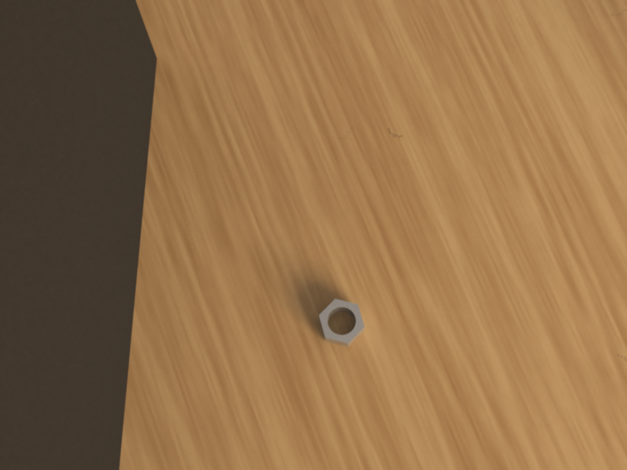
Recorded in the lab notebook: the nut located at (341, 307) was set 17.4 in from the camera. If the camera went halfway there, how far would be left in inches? 8.7 in
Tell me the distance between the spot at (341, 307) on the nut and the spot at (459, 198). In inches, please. 2.9 in
